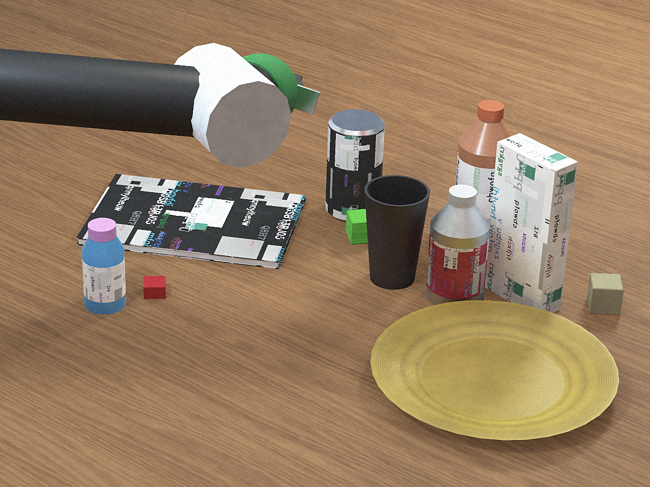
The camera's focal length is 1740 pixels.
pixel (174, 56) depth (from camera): 2.47 m.
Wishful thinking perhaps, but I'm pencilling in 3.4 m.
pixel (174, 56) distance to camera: 2.47 m.
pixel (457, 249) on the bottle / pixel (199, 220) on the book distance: 0.34 m.
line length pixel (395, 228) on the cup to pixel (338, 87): 0.54 m.
